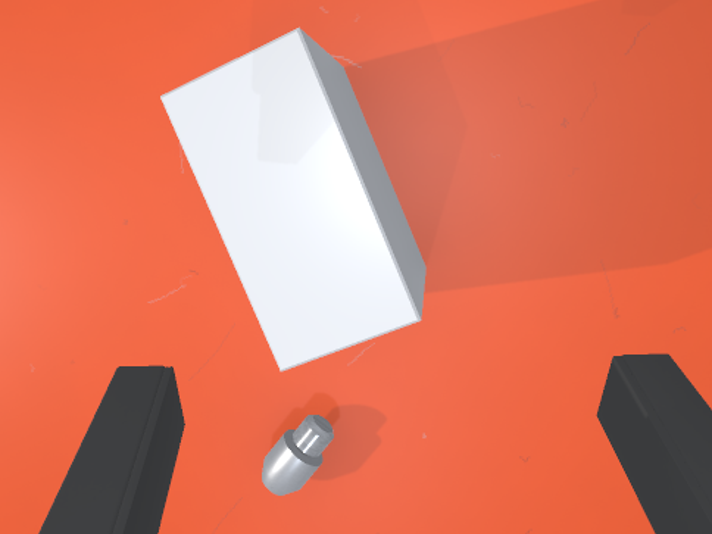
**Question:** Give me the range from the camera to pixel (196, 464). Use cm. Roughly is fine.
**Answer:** 28

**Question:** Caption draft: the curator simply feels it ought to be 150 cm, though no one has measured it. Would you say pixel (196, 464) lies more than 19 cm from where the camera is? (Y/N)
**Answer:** Y

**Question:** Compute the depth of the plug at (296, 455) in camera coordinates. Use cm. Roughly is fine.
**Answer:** 26

